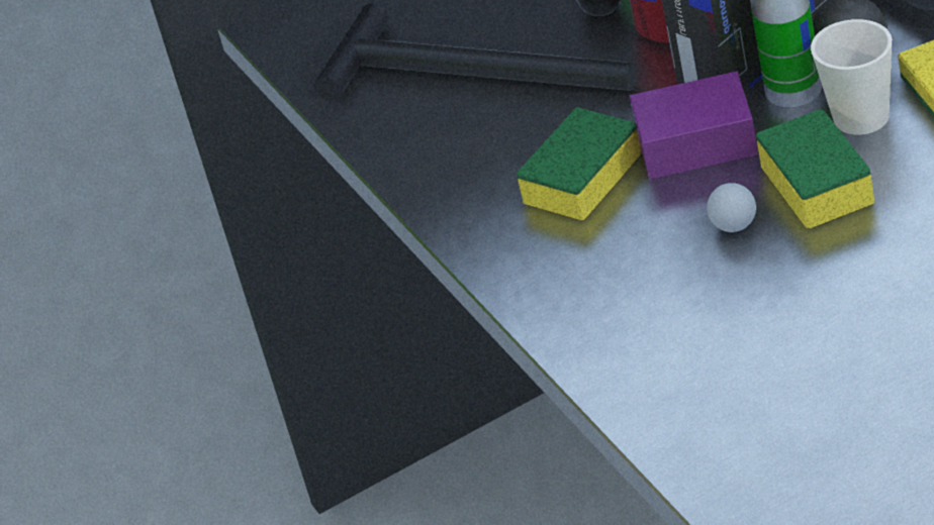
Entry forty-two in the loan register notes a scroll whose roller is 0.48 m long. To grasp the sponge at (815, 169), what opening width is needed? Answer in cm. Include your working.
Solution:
Depth ≈ 240.1 cm
Opposite edges: (780, 193), (849, 143)
Apparent size = √((849 − 780)² + (193 − 143)²) = 85 px
Focal length ≈ 2940 px
True size = depth × apparent size / focal length = 240.1 × 85 / 2940 = 6.9 cm
